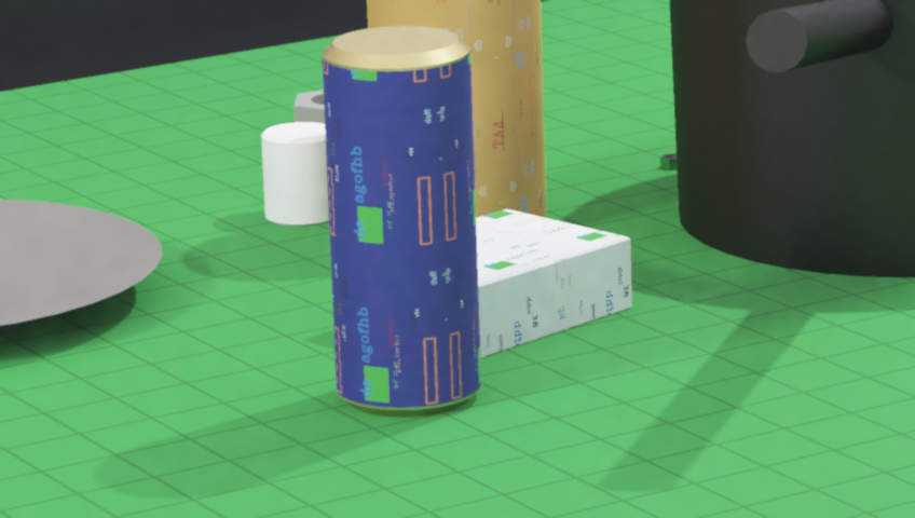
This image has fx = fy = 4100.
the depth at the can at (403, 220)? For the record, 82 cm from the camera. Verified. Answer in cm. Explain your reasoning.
Distance = 82.0 cm (from the question)
So the depth is 82.0 cm.
